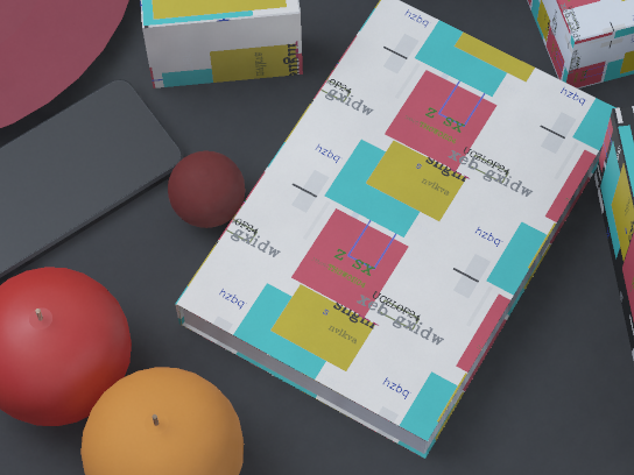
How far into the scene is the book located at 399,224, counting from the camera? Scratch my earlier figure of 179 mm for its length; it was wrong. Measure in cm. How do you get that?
Real span ~ 22.7 cm
Edge pixels: (296, 388), (496, 49)
Span in pixels = sqrt((496 - 296)**2 + (388 - 49)**2) = 394 px
Focal length ~ 1920 px
Depth = focal length * real span / span in pixels = 1920 * 22.7 / 394 = 110.6 cm
